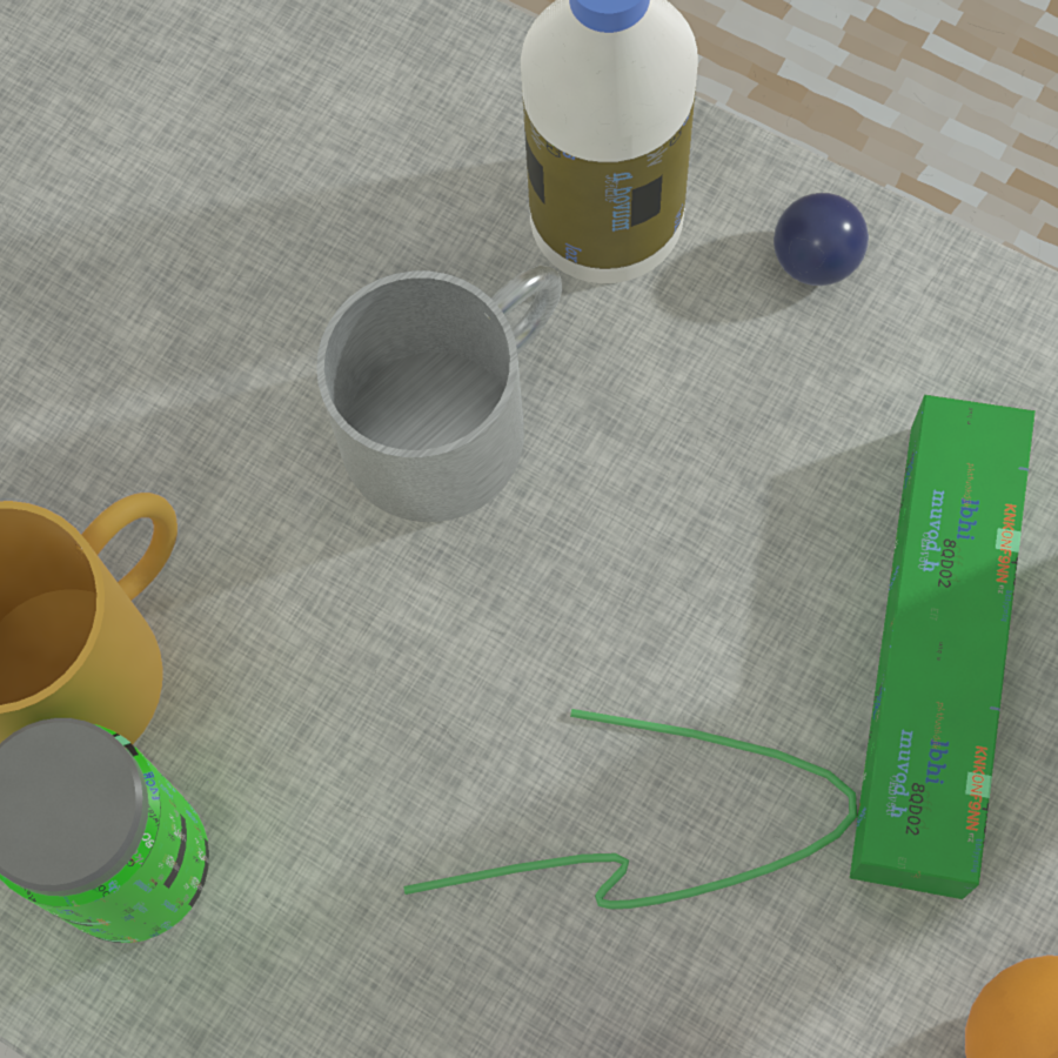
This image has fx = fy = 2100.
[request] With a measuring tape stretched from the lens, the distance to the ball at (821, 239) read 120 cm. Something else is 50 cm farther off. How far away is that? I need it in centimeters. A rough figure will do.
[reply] 170 cm.
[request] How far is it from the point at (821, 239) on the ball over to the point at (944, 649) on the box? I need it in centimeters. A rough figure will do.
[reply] ~25 cm.
